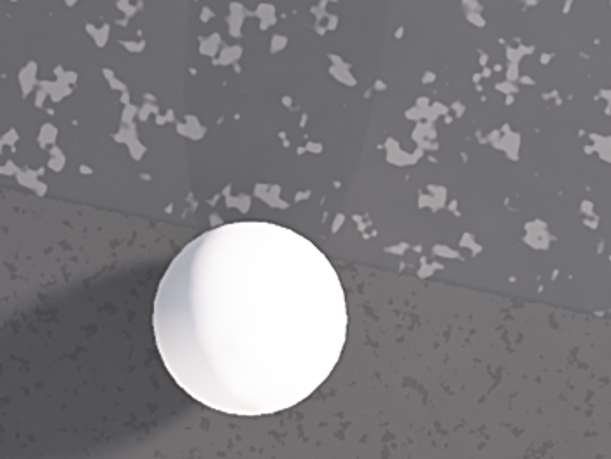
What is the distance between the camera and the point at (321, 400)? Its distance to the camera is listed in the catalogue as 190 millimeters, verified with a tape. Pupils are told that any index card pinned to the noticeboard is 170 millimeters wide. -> 190 millimeters from the camera.
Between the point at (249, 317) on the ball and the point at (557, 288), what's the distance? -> It comes to 65 millimeters.
